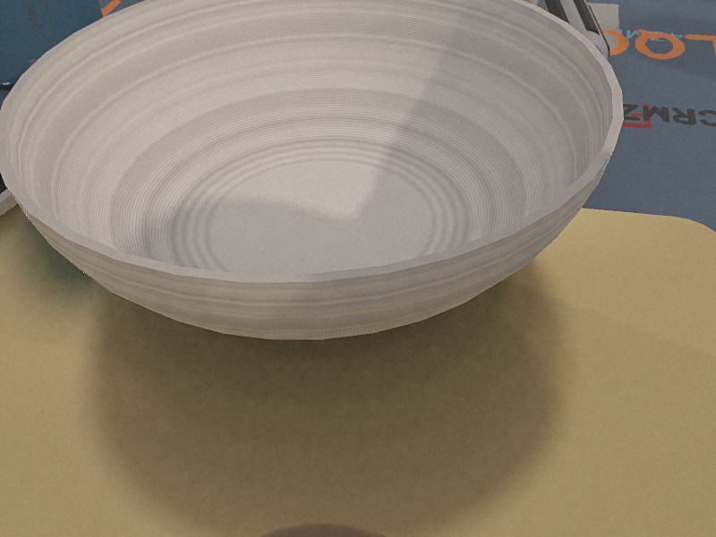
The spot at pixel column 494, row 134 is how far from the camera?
31.6 cm
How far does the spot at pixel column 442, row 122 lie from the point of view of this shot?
33.2 cm
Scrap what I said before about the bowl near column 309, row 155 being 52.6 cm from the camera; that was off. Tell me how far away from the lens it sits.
33.6 cm
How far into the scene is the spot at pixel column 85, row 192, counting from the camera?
28.4 cm
